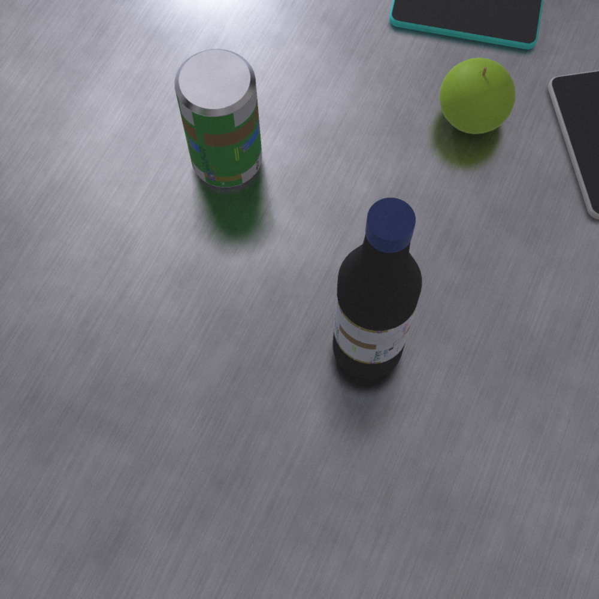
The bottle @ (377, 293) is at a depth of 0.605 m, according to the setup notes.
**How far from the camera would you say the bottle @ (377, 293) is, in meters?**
0.605 m

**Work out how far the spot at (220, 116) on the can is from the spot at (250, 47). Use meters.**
0.199 m

